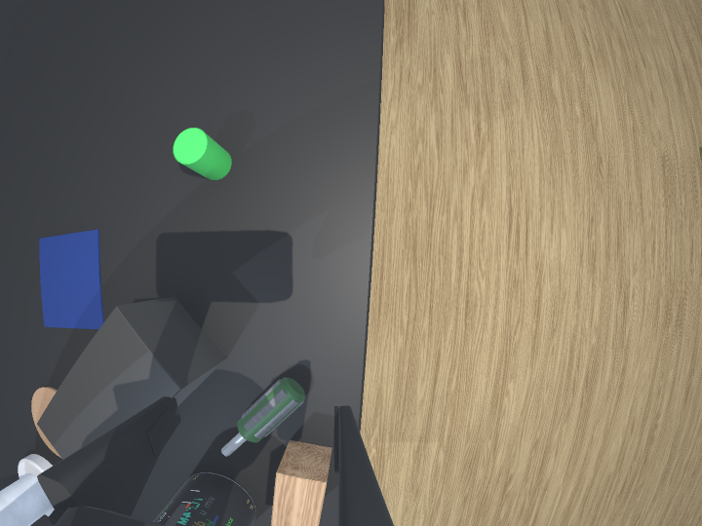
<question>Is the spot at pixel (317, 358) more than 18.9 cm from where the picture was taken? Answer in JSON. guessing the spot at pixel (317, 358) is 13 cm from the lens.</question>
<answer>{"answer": true}</answer>
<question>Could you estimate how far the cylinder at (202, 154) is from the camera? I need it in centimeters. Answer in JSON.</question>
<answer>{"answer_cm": 22.2}</answer>
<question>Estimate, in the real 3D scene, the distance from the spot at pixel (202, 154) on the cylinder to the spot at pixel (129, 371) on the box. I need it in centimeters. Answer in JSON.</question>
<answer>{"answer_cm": 15.2}</answer>
